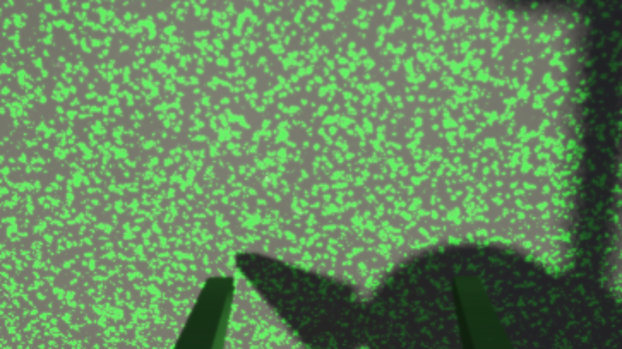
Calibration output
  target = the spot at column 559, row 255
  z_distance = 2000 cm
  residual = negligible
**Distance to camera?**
I think there's been a mix-up: it looks like 18.9 cm, not 2000 cm.

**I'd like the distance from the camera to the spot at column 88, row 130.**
The depth is 18.2 cm.

